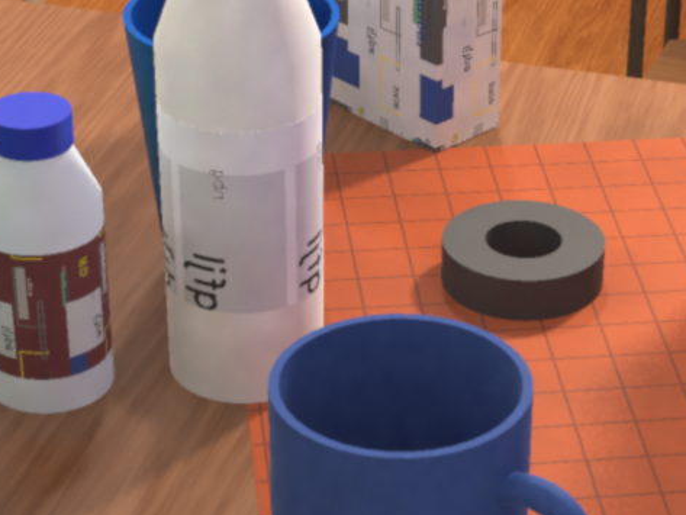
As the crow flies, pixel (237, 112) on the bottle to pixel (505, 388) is 17.2 cm.
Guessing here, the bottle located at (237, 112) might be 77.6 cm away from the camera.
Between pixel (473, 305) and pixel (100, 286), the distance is 16 cm.
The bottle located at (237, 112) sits 83.2 cm from the camera.
